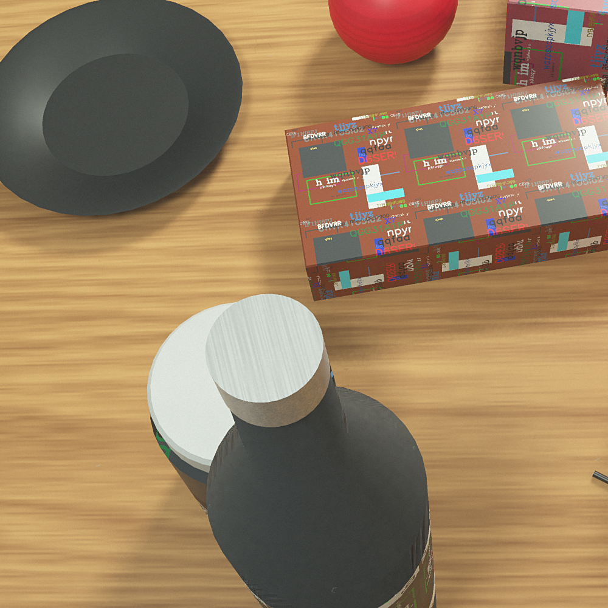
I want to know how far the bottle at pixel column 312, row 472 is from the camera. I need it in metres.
0.324m
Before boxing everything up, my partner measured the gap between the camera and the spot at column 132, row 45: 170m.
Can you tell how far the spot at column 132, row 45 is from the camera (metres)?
170m can't be right. It looks like about 0.719m.
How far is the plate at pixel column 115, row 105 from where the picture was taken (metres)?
0.701m
